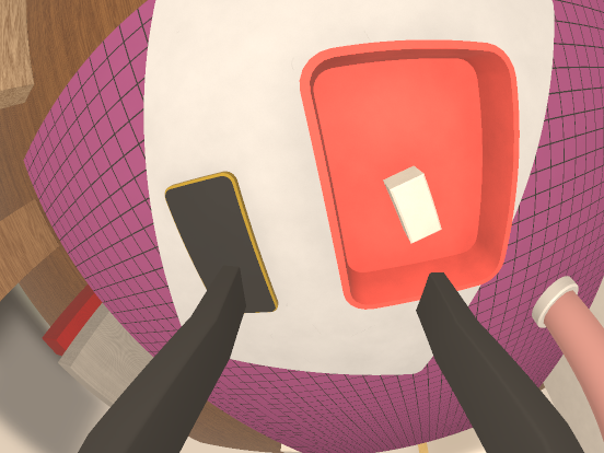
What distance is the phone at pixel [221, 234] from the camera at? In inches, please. 8.2in.
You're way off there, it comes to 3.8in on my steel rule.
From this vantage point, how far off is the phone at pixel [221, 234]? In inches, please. 3.8in.
